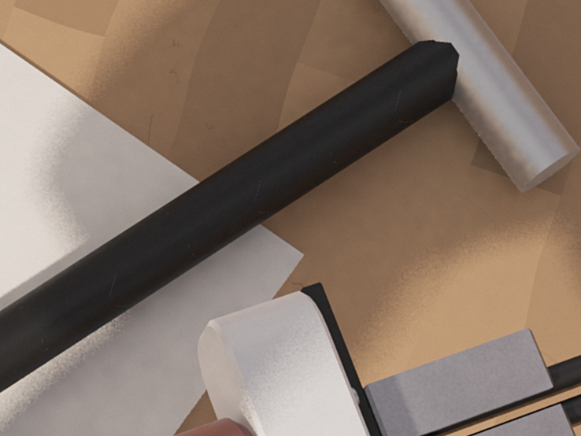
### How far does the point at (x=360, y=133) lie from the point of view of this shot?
24 inches

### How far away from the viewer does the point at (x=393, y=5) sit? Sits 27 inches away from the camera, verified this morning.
27 inches

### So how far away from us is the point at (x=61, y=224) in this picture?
27 inches

